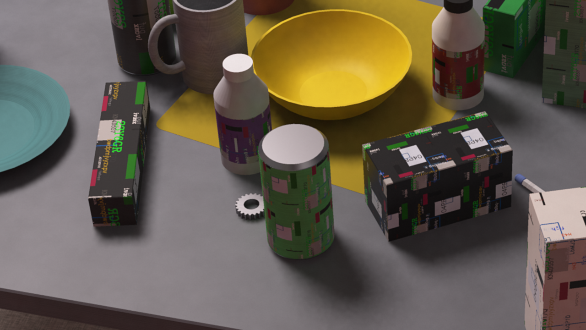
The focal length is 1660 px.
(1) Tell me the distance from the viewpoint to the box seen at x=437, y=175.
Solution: 1.58 m
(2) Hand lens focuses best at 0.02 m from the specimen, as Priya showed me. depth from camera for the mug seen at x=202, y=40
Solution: 1.76 m
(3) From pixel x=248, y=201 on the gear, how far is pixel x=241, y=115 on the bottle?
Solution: 0.09 m
